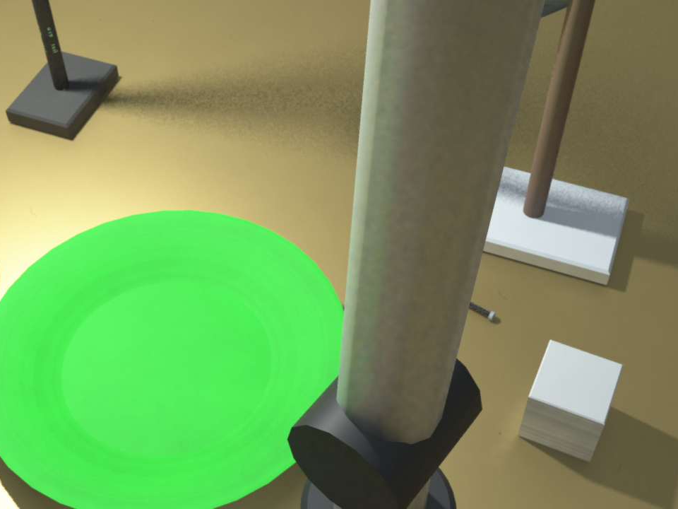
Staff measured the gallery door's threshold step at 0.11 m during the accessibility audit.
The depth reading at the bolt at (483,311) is 0.703 m.
